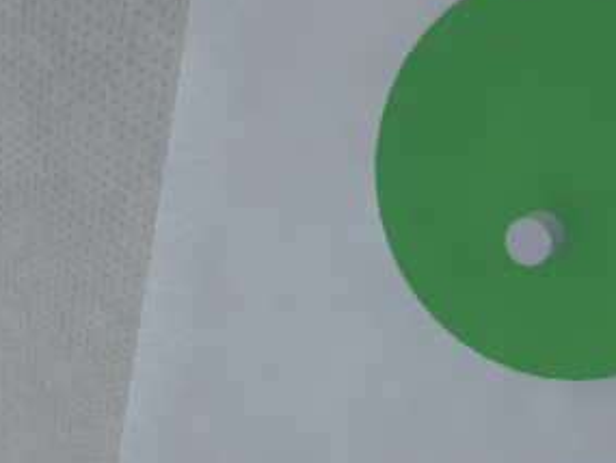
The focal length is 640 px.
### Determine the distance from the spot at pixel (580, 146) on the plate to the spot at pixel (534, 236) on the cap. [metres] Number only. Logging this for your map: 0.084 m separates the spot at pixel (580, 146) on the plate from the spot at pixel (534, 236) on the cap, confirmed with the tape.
0.084

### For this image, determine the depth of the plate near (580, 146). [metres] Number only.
0.511

